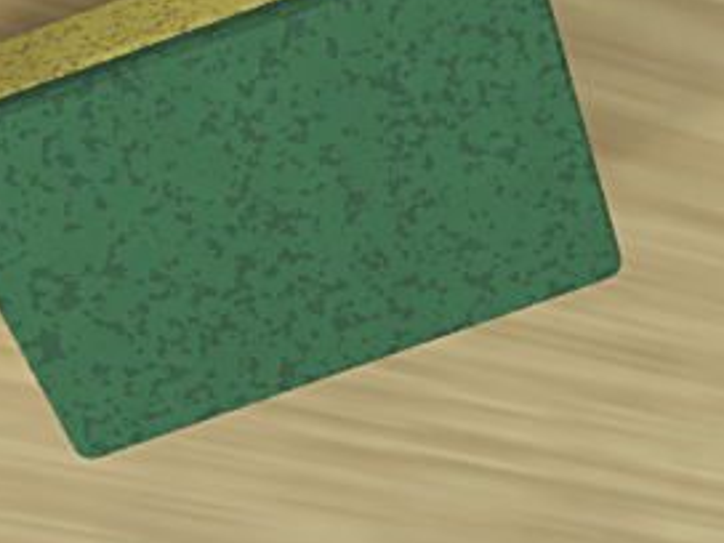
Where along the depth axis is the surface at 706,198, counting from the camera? 26.4 centimeters, roughly.
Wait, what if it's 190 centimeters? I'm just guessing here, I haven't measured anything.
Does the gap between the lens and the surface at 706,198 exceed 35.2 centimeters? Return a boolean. False
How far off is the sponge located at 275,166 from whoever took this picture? 21.9 centimeters or so.
